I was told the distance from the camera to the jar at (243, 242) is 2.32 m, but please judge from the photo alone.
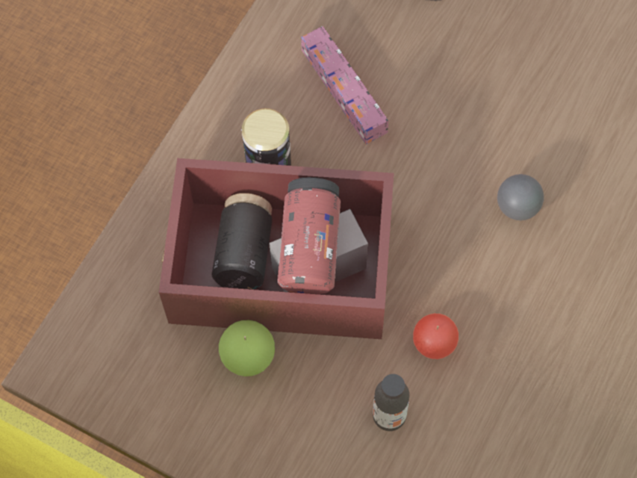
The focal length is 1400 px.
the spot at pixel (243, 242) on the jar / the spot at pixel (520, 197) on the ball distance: 0.4 m.
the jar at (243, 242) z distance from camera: 1.93 m.
